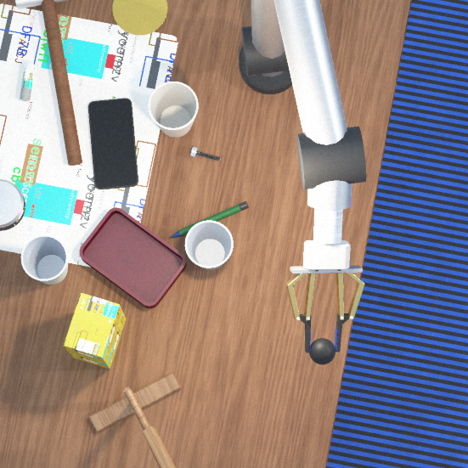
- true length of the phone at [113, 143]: 0.16 m.
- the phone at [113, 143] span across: 0.07 m.
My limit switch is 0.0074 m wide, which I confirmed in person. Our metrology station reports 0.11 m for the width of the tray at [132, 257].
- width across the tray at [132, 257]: 0.11 m.
